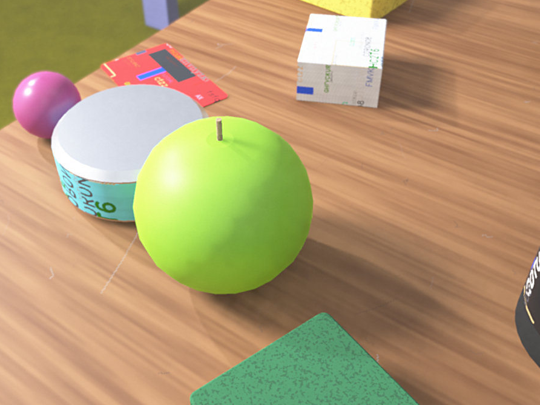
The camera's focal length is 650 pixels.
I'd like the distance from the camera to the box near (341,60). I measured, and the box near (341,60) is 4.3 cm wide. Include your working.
True size ~ 4.3 cm (given)
Edge pixels: (299, 56), (382, 63)
Apparent size = sqrt((382 - 299)**2 + (63 - 56)**2) = 83 px
Depth = focal length * true size / apparent size = 650 * 4.3 / 83 = 33.7 cm
